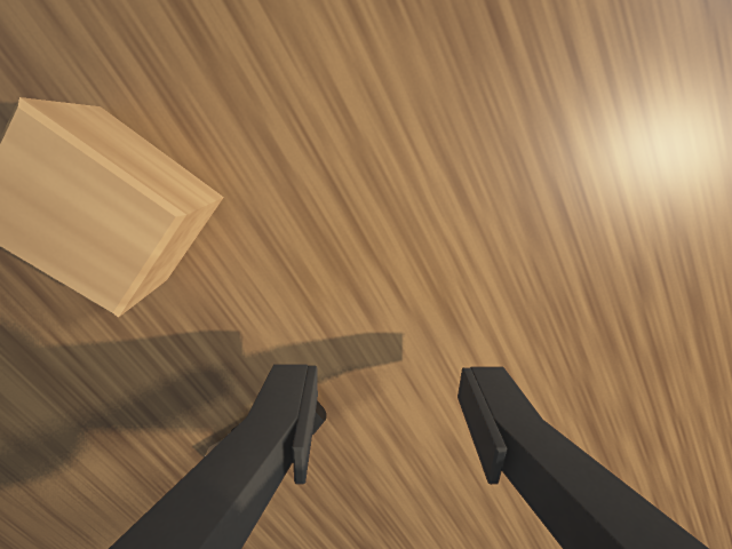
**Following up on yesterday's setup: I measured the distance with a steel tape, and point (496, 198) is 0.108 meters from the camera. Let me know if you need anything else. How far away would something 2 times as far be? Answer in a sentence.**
Going by the figure you gave, it's 0.216 meters.

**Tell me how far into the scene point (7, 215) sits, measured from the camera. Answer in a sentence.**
That's 0.079 meters.

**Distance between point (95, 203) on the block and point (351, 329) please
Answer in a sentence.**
It comes to 0.076 meters.

